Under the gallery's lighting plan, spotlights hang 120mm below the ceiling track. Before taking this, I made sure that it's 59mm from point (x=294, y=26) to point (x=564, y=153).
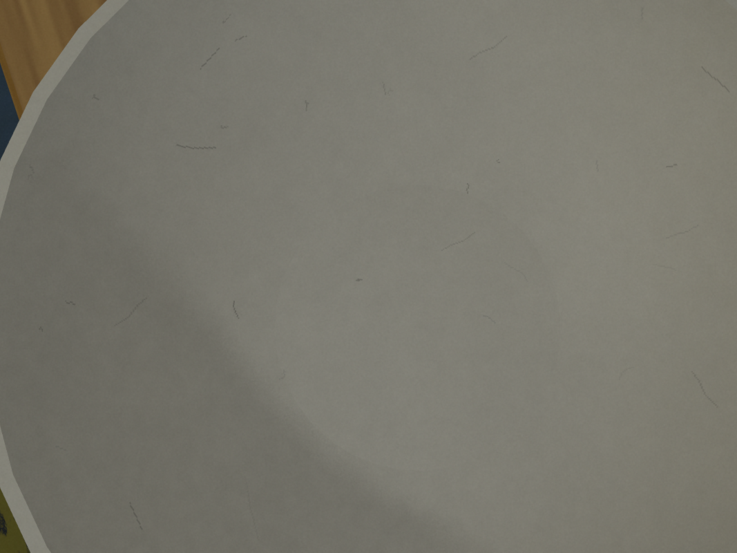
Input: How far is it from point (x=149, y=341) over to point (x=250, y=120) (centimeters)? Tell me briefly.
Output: Between point (x=149, y=341) and point (x=250, y=120), the distance is 4.7 centimeters.
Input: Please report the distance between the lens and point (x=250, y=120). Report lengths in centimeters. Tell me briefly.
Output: Point (x=250, y=120) sits 19.8 centimeters from the camera.
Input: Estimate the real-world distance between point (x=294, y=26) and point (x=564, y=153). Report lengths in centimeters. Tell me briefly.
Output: A straight line from point (x=294, y=26) to point (x=564, y=153) would be 5.9 centimeters long.
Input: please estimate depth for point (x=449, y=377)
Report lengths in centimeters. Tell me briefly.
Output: The camera is separated from point (x=449, y=377) by 20.3 centimeters.
